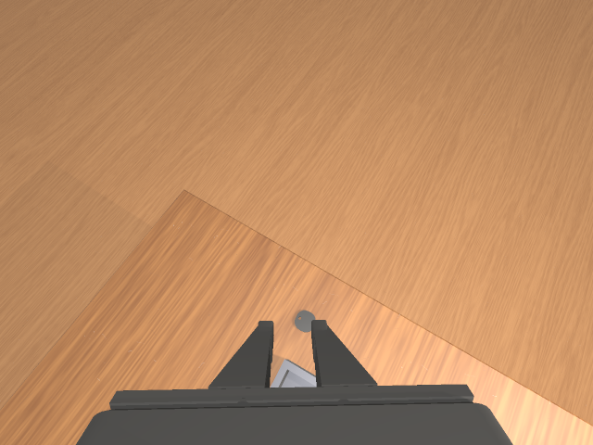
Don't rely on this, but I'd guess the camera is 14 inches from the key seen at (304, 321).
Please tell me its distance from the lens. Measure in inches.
17 inches.
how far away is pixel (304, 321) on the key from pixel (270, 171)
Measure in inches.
49 inches.
